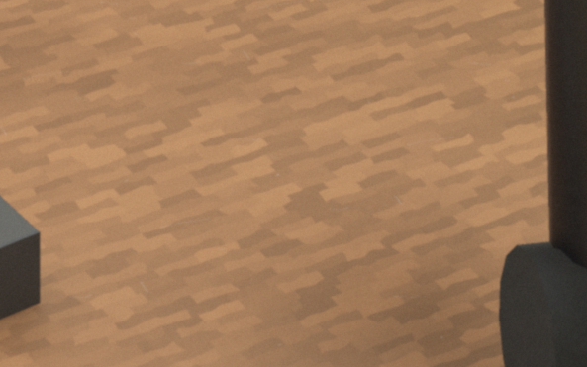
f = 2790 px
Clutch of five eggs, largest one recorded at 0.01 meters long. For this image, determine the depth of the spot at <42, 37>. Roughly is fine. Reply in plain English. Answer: Along the camera's viewing axis, the spot at <42, 37> is 2 meters out.
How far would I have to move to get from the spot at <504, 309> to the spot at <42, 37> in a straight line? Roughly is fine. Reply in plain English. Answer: The 3D distance between the spot at <504, 309> and the spot at <42, 37> comes to 0.5 meters.
